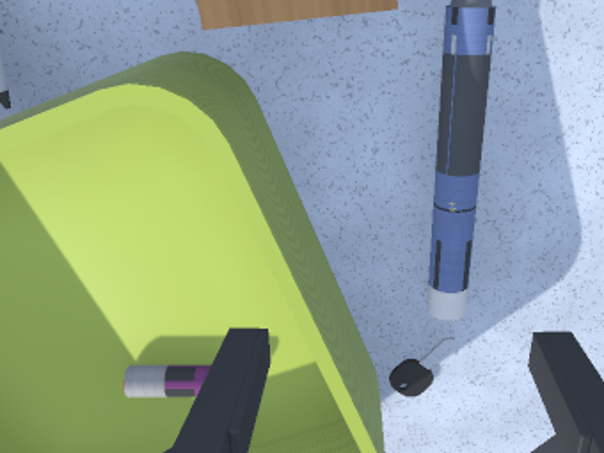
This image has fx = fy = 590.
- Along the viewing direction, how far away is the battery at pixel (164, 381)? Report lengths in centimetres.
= 26.4
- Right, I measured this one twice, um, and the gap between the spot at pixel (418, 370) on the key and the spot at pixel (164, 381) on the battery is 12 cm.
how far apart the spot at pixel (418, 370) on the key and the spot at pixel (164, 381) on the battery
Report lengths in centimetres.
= 12
